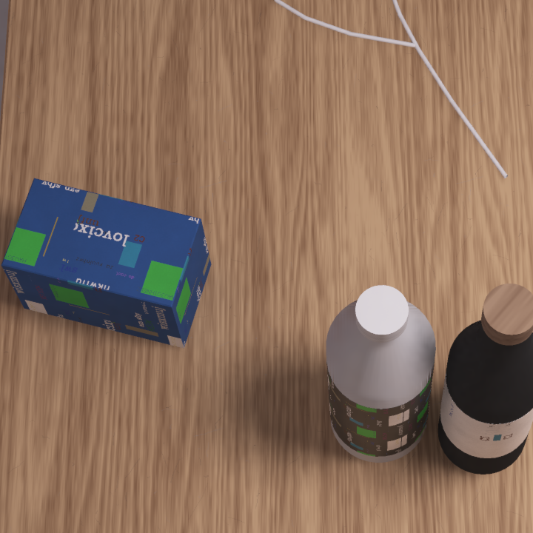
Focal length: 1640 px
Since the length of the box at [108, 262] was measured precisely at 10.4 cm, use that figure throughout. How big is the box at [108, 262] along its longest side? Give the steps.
Real span ≈ 10.4 cm (given)
There's nothing to calculate: the length is 10.4 cm.
